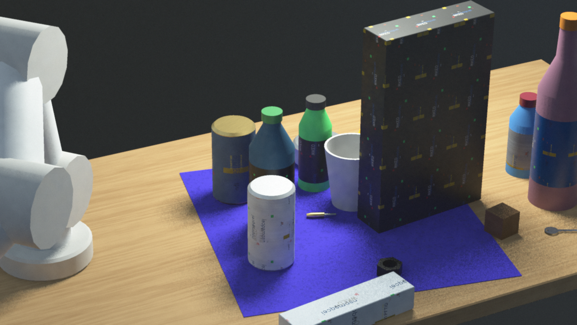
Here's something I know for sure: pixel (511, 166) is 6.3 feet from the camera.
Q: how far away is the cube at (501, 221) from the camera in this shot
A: The camera is 5.8 feet from the cube at (501, 221).
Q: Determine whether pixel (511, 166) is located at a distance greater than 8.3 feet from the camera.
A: No.
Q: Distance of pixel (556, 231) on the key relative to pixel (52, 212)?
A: Straight line: 2.1 feet.
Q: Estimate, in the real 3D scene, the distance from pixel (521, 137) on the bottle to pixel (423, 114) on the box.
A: Straight line: 0.6 feet.
